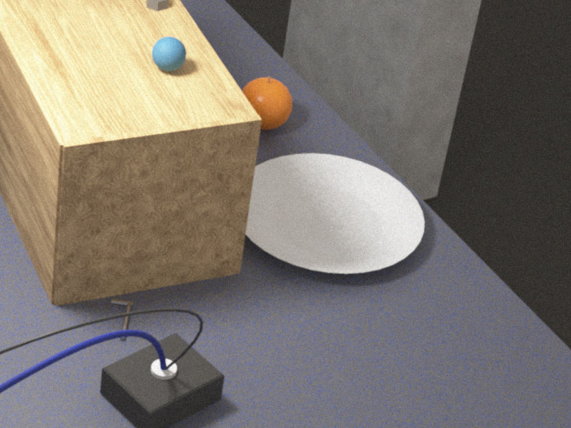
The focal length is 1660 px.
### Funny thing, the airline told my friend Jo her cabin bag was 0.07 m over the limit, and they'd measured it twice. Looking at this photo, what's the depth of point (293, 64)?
3.76 m

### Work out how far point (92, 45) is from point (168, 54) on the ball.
0.11 m

